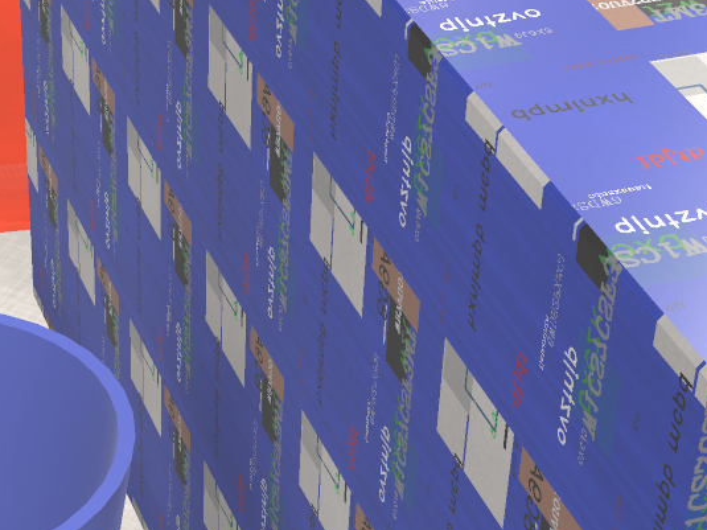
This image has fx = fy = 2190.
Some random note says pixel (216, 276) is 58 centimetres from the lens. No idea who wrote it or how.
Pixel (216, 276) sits 40.2 centimetres from the camera.
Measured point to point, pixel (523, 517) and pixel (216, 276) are 13 centimetres apart.
